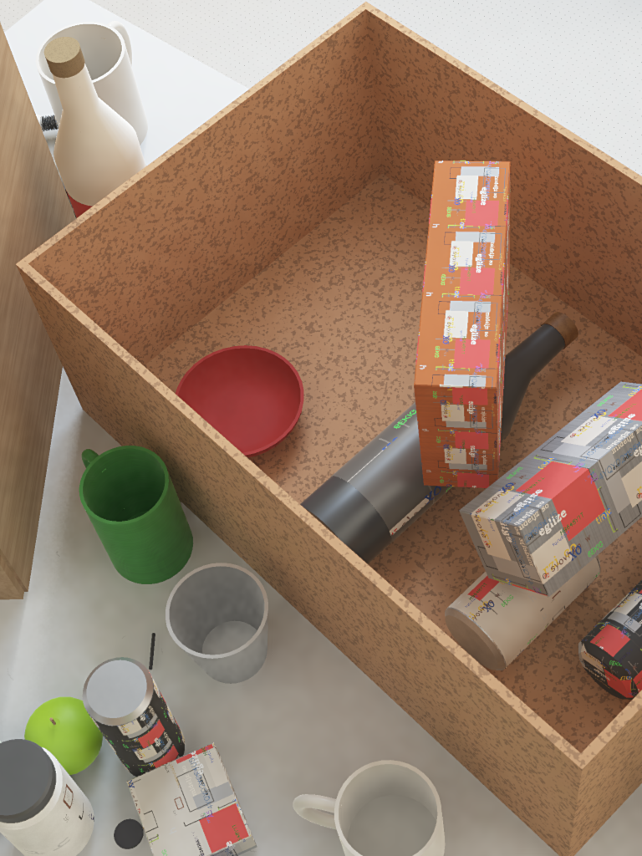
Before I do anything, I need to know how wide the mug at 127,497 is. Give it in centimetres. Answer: 7.1 centimetres
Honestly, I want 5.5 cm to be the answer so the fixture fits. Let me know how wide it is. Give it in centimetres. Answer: Around 7.1 centimetres across.
